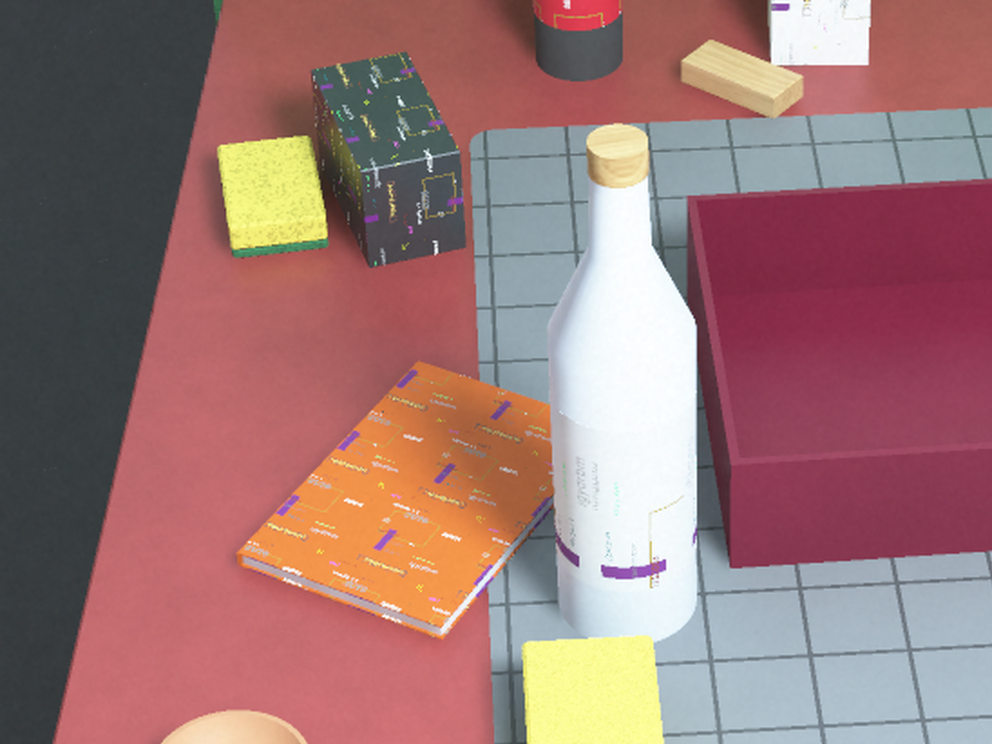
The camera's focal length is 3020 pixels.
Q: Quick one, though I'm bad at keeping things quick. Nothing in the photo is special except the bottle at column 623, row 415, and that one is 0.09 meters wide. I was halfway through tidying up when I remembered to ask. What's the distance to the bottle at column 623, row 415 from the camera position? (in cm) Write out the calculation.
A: True span ≈ 9.0 cm, as given
Endpoints: (549, 383), (696, 383)
Span in the image = 696 − 549 = 147 px
Depth = focal length × true span / span in the image = 3020 × 9.0 / 147 = 184.9 cm
